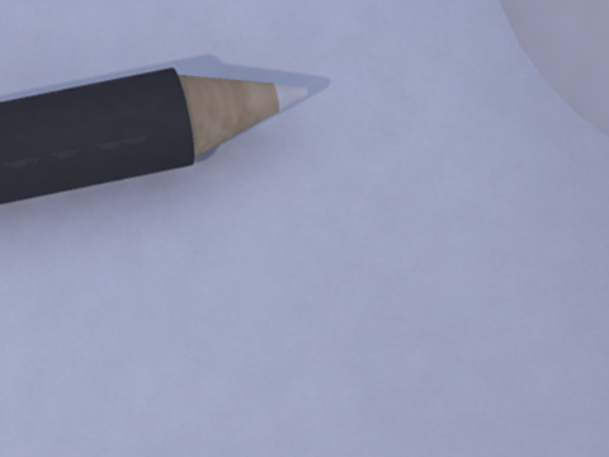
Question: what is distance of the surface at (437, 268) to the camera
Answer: Roughly 46 centimetres.

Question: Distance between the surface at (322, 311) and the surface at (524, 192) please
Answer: Estimated: 3.2 centimetres.

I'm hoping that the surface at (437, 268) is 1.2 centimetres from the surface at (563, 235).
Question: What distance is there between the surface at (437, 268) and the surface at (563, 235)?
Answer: About 1.7 centimetres, straight-line.

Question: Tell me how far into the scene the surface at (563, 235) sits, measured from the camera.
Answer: Approximately 46.3 centimetres.

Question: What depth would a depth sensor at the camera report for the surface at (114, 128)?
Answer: Close to 45.2 centimetres.

